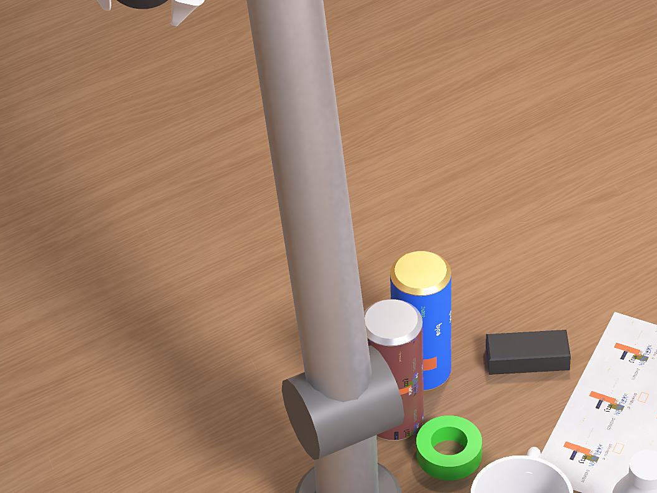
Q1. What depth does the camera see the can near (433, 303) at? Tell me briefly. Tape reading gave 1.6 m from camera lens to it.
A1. Based on your figure, 1.6 m.

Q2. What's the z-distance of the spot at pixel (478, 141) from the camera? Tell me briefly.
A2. 1.88 m from the camera.

